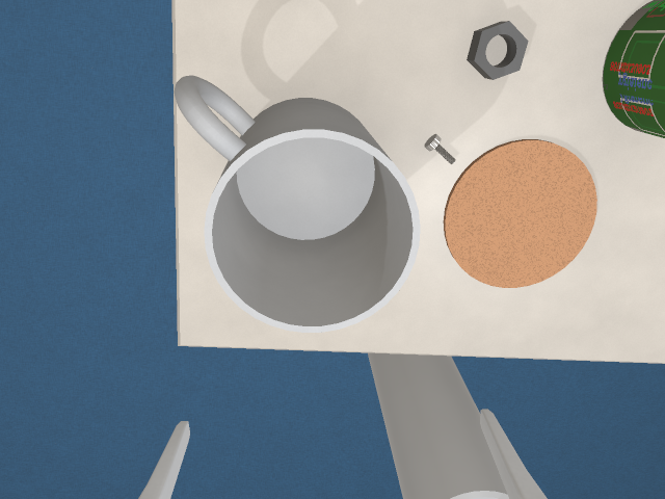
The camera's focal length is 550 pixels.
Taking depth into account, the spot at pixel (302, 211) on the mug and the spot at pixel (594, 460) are 169.8 cm apart.
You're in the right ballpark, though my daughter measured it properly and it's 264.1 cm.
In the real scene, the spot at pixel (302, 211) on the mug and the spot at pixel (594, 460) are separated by 264.1 cm, point to point.
